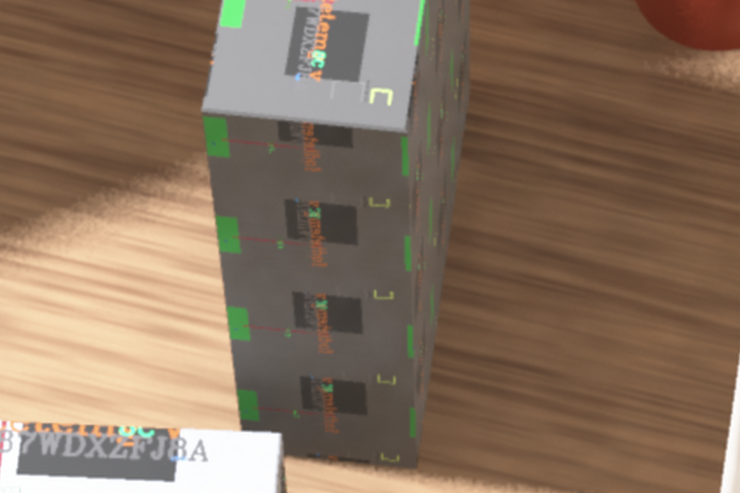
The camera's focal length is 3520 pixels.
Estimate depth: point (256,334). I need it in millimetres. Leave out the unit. 1112
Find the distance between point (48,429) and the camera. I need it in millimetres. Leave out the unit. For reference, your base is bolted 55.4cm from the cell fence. 1135
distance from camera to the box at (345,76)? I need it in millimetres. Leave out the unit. 1001
